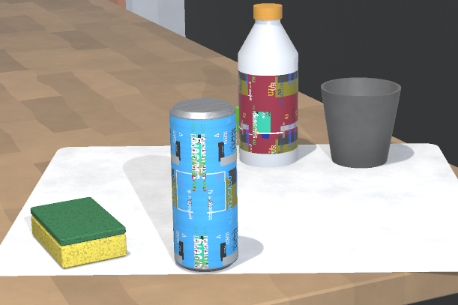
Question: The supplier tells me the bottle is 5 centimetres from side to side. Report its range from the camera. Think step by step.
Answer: Physical size ≈ 5.0 cm, as given
Endpoints: (238, 85), (297, 85)
Apparent size = 297 − 238 = 59 px
Focal length ≈ 1030 px
Distance = focal length × physical size / apparent size = 1030 × 5.0 / 59 = 87.3 cm
